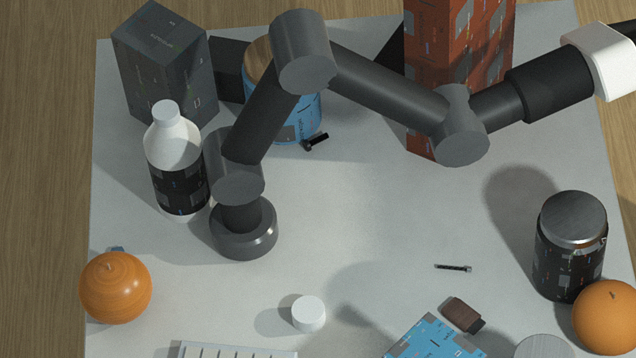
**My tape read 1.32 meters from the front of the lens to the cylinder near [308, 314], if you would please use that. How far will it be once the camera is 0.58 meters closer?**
0.74 meters.

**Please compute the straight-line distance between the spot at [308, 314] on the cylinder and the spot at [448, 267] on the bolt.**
About 0.13 meters.

